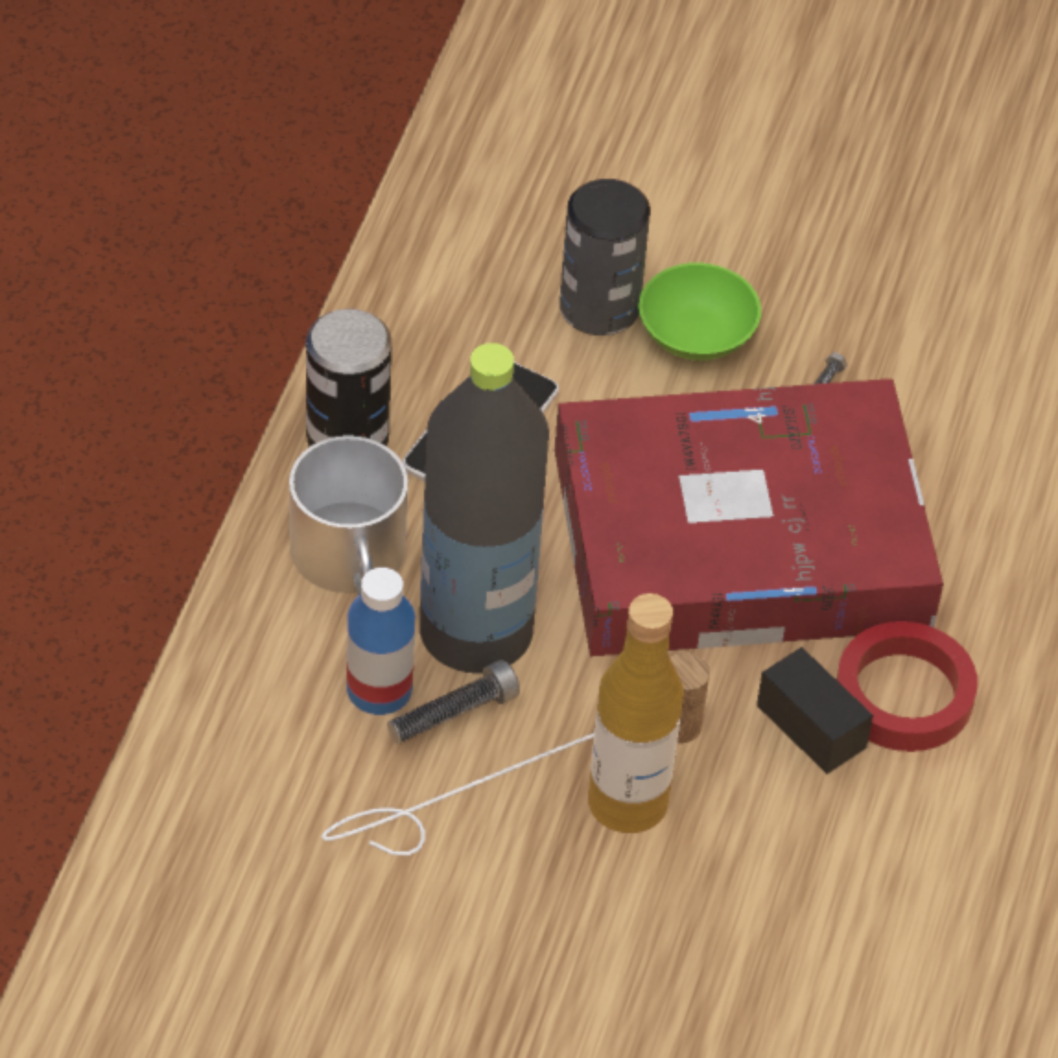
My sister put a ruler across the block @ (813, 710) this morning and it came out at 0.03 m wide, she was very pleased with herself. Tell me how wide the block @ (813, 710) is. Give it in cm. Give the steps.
Actual size = 3.0 cm (from the question)
Answer: 3.0 cm
